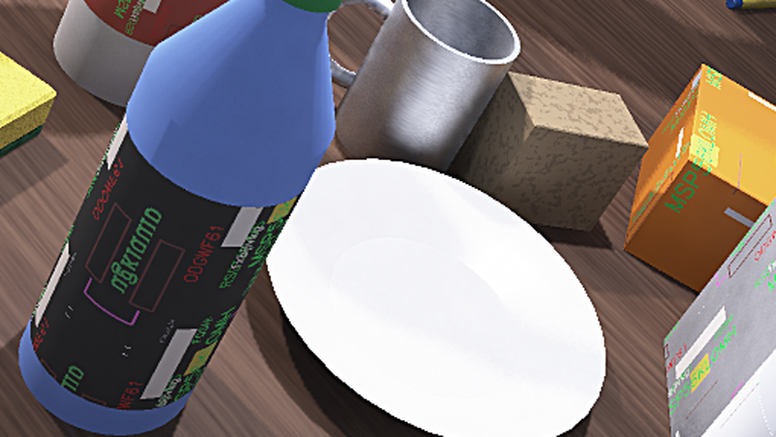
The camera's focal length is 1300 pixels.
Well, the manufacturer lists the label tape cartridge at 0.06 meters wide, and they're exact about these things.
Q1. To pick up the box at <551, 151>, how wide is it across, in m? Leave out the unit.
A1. 0.09

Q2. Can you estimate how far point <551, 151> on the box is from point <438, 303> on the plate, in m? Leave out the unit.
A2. 0.111

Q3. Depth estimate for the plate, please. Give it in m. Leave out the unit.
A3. 0.643

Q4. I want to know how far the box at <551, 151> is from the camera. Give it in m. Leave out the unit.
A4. 0.71

